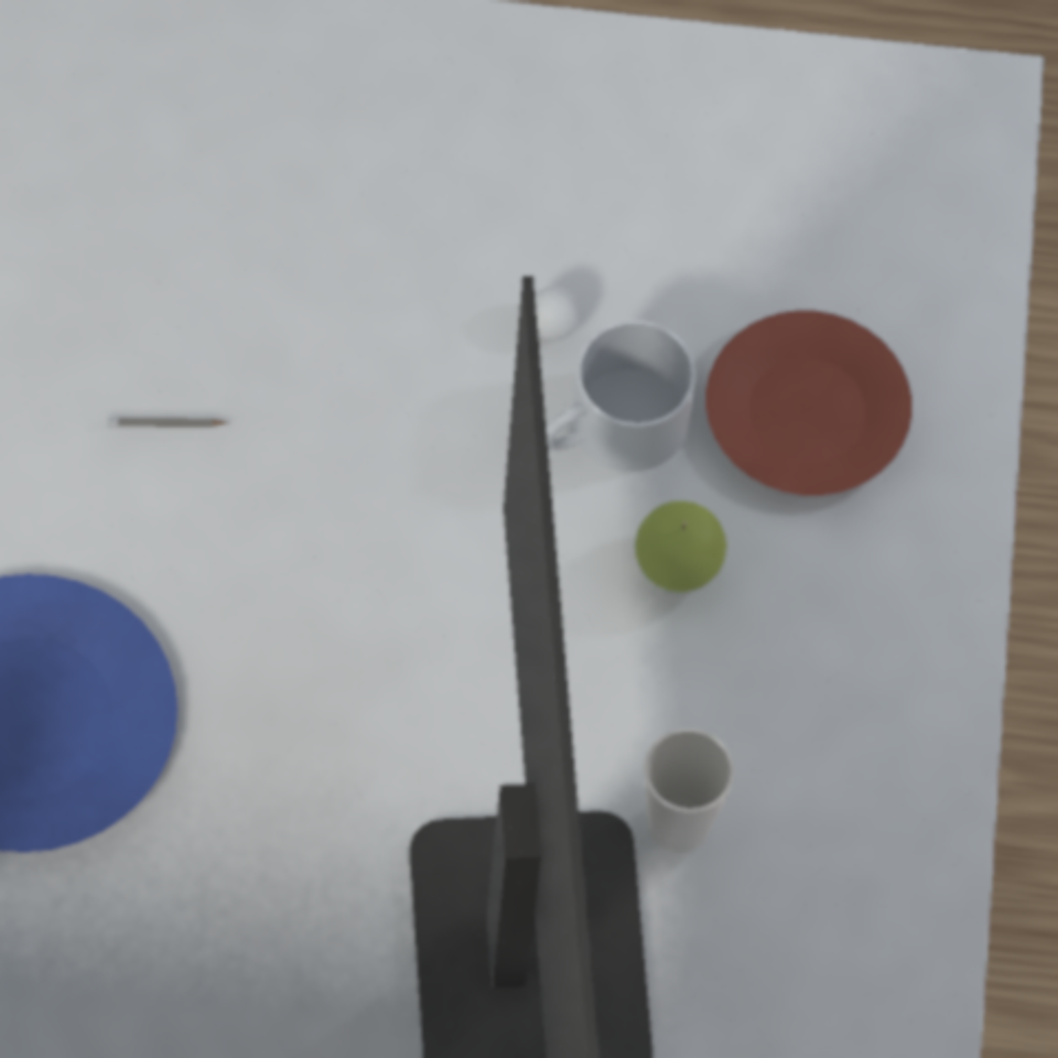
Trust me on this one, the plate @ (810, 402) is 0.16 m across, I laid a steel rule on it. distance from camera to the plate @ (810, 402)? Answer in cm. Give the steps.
Real span ≈ 16.0 cm (your figure)
Edge pixels: (706, 403), (911, 403)
Apparent span = 911 - 706 = 205 px
Focal length ≈ 4700 px
Depth = focal length × real span / apparent span = 4700 × 16.0 / 205 = 366.8 cm
